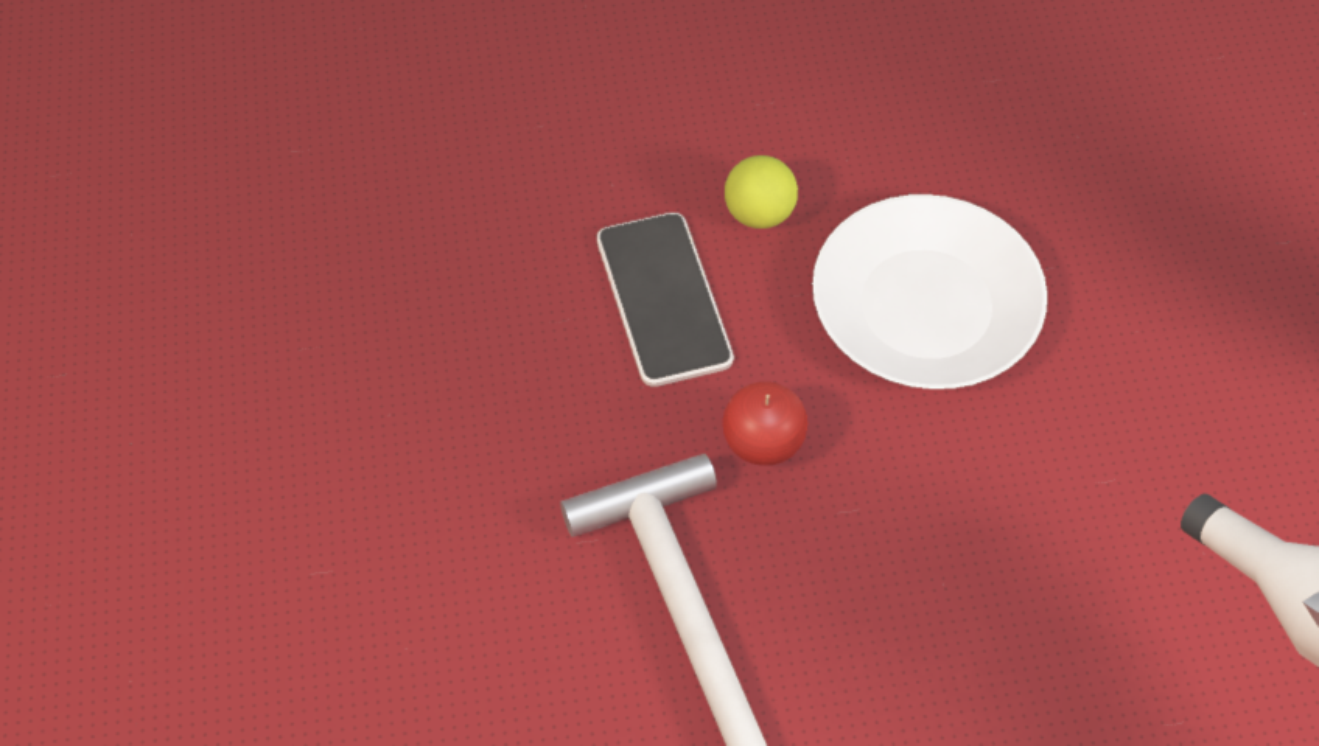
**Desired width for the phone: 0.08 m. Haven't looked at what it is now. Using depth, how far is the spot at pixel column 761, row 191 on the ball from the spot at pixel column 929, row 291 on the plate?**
~0.15 m.

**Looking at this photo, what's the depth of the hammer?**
~1.43 m.

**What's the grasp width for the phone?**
~0.07 m.

